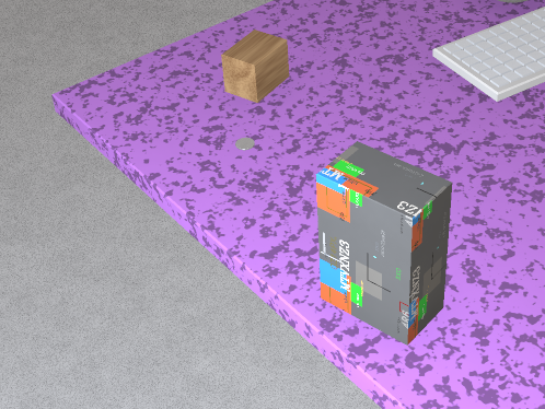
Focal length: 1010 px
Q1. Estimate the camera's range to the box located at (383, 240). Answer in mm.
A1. 889 mm

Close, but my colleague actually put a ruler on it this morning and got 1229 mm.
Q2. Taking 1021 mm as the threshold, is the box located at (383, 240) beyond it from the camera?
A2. yes

